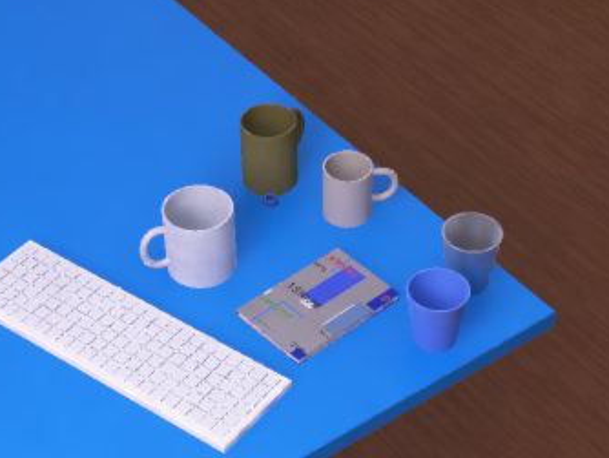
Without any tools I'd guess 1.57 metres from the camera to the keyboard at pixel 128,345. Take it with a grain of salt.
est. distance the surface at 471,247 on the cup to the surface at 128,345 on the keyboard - 0.46 metres.
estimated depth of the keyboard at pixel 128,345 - 1.83 metres.
